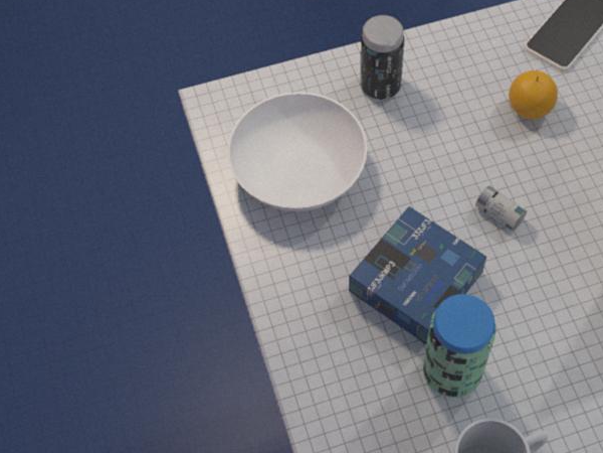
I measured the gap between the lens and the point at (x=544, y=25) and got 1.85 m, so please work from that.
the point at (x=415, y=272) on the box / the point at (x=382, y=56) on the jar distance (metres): 0.39
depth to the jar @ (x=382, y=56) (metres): 1.68
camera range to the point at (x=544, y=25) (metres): 1.85
